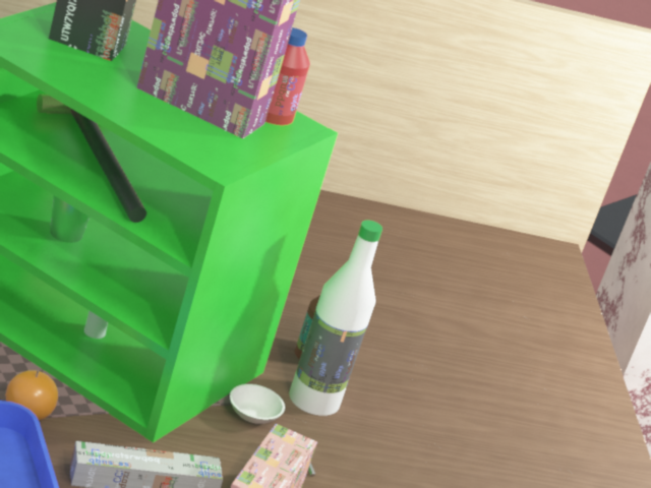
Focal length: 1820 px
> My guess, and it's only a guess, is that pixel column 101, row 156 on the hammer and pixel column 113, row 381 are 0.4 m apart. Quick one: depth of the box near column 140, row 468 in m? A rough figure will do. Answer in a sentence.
Its depth is about 2.3 m.
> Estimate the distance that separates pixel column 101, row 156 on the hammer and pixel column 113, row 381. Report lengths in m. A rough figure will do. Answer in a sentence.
It's about 0.3 m.
